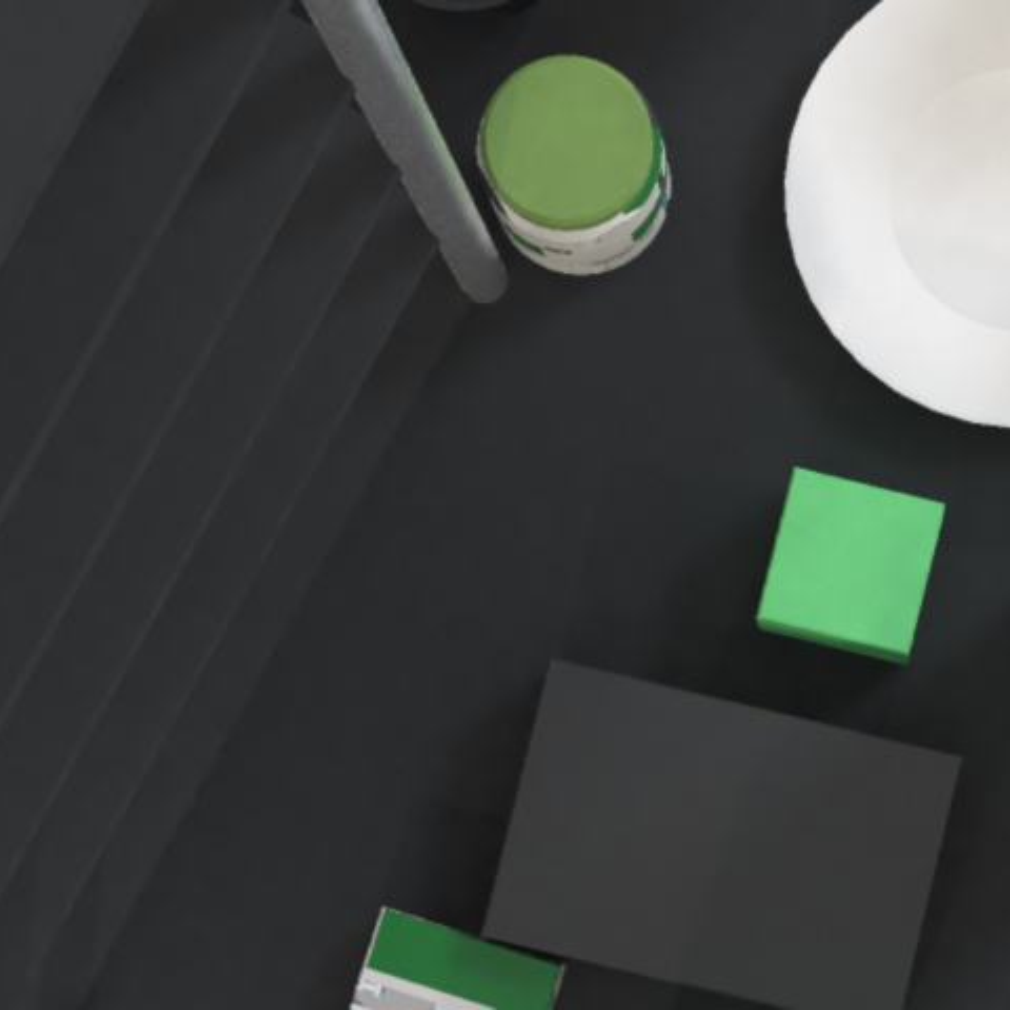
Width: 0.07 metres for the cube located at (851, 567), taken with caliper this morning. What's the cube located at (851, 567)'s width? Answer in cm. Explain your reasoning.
True span = 7.0 cm (as stated)
Answer: 7.0 cm
